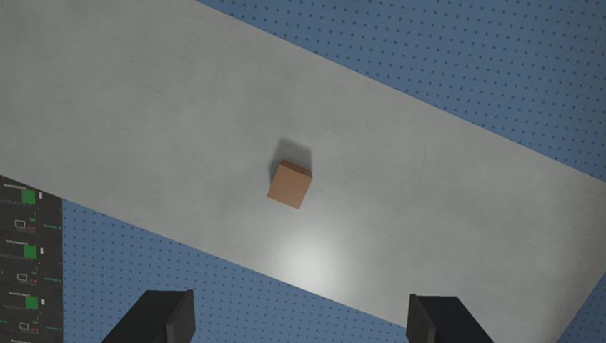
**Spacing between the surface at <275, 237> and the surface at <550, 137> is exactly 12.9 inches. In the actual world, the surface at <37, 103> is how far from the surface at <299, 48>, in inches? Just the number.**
11.4

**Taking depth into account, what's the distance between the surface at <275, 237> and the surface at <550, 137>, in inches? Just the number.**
12.9

